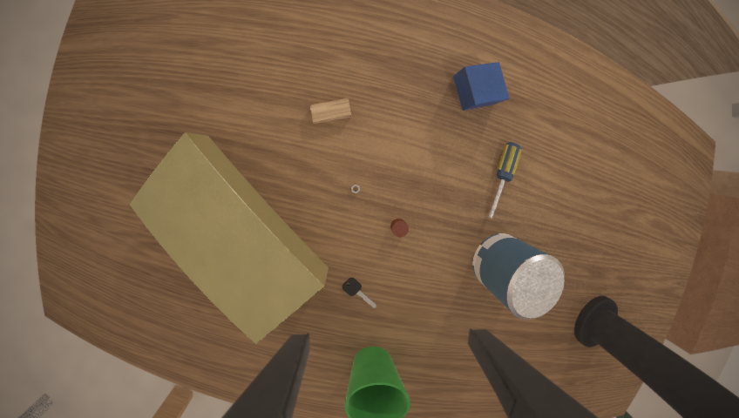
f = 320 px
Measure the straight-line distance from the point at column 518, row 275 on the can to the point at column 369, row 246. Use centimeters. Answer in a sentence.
I get 18 centimeters.

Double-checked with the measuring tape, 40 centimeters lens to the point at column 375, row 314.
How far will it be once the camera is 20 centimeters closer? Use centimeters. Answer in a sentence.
Going by the figure you gave, it's 20 centimeters.

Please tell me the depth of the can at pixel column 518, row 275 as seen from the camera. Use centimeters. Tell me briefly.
Depth: 28.7 centimeters.

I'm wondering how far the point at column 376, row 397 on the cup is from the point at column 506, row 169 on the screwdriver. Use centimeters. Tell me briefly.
Straight line: 33.3 centimeters.

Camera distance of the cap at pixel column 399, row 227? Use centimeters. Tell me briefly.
36.7 centimeters from the camera.

